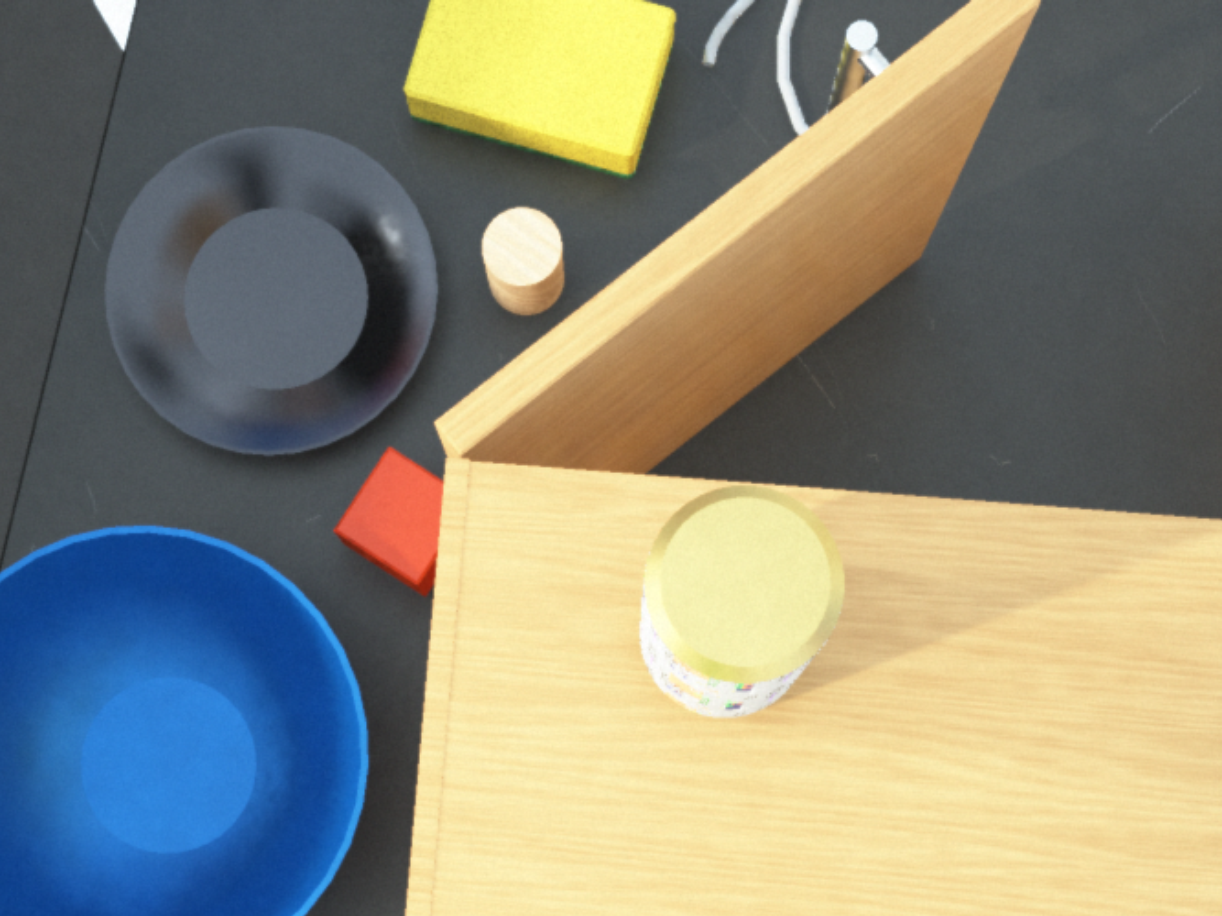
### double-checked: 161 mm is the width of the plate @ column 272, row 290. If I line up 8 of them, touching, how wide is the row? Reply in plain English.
Going by the figure you gave, it's 1288 mm.

